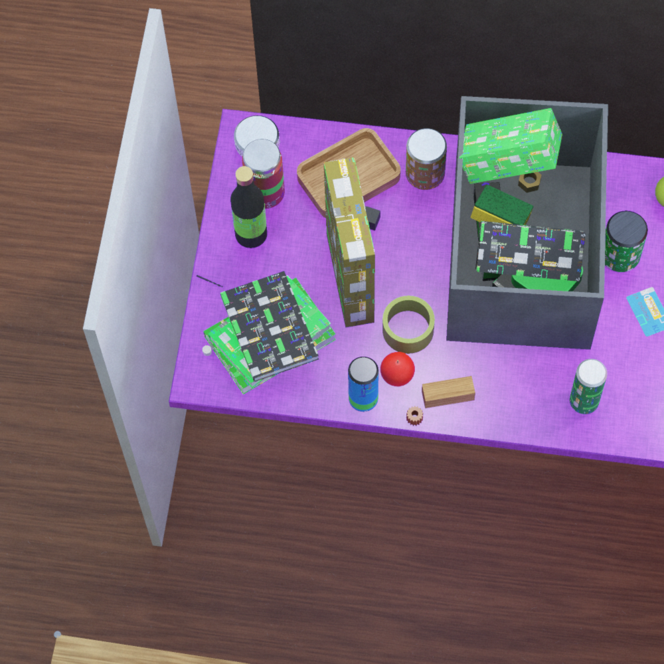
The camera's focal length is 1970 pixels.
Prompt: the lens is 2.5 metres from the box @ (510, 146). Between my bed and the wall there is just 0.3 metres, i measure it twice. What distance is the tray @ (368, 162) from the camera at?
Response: The depth is 2.71 metres.

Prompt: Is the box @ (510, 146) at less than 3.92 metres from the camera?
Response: yes

